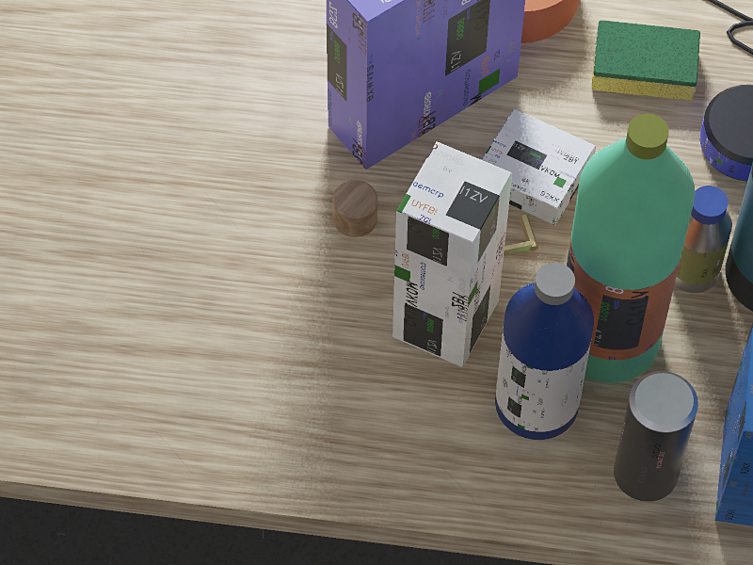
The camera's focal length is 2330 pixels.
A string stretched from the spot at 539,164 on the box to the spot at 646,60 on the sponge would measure 0.5ft.
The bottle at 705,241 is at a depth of 6.3ft.
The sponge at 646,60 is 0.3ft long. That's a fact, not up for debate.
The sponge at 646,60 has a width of 0.2ft.
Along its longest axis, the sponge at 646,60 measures 0.3ft.
